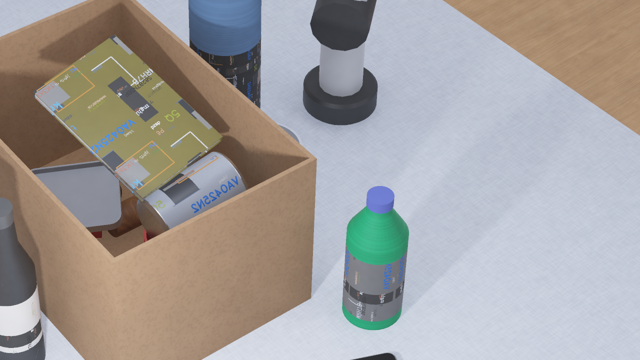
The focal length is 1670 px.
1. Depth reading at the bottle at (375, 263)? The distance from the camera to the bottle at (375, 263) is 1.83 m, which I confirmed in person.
Relative to the camera, the bottle at (375, 263) sits at a depth of 1.83 m.
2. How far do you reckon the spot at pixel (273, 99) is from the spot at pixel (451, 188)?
As the crow flies, the spot at pixel (273, 99) to the spot at pixel (451, 188) is 0.28 m.
